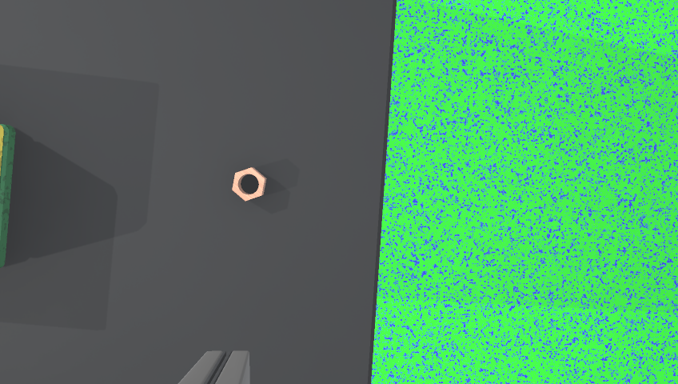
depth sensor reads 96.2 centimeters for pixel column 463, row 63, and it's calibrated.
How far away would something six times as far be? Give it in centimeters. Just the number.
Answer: 577.2
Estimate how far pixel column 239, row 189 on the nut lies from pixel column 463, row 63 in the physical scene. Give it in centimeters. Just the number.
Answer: 87.4
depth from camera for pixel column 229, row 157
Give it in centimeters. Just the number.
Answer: 20.6
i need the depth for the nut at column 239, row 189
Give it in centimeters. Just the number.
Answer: 20
